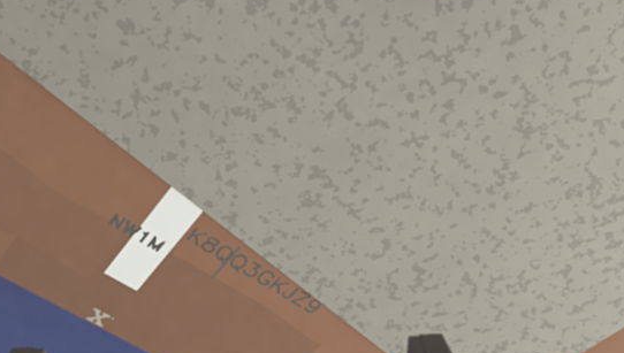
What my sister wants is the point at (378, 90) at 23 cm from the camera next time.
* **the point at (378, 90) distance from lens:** 28 cm
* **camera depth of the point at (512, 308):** 35 cm
